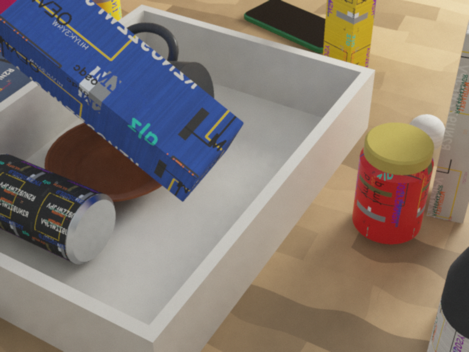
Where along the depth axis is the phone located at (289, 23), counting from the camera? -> 98 cm
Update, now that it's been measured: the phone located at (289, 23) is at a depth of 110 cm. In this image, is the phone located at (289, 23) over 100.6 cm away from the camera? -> Yes
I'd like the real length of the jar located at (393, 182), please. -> 12.3 cm
